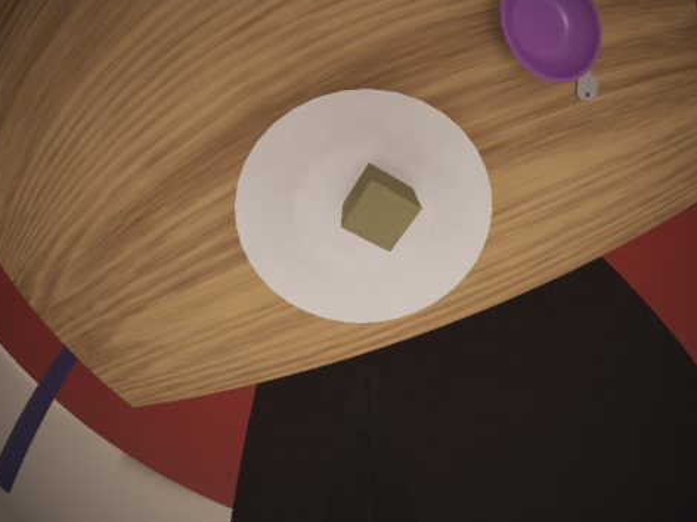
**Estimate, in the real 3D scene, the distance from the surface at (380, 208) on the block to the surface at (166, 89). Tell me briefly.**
approx 6.8 inches

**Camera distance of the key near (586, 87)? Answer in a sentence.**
I'd estimate 6.6 inches.

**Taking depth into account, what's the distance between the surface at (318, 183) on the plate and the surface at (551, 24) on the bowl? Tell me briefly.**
About 8 inches, straight-line.

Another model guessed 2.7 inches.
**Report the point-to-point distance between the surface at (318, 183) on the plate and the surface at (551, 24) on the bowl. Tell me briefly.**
8 inches

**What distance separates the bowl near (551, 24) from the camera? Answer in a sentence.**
I'd say 5.7 inches.

